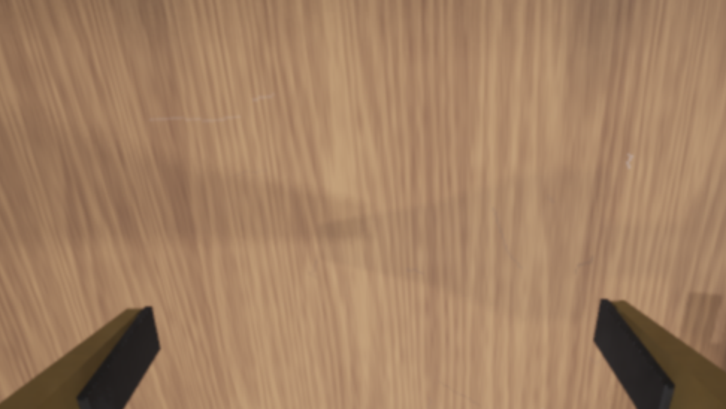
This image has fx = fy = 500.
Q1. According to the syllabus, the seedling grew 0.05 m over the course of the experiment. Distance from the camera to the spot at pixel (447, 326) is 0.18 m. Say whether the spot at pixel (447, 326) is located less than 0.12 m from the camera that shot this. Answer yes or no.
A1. No.

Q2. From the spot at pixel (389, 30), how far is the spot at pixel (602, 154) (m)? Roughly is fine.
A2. Measured in 3D, the distance from the spot at pixel (389, 30) to the spot at pixel (602, 154) is 0.08 m.

